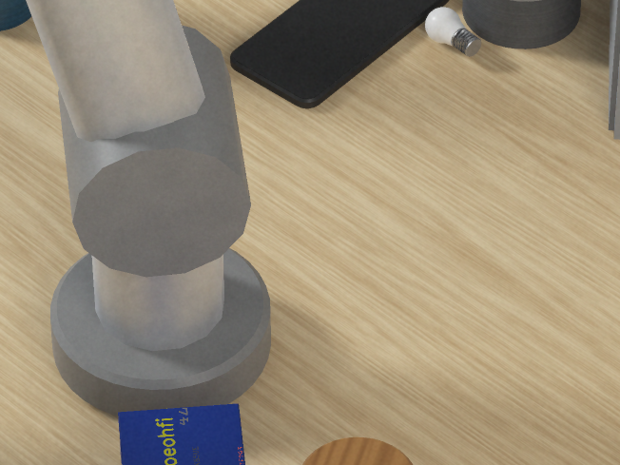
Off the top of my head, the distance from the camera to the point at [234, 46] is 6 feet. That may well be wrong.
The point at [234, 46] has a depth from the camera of 7.5 feet.
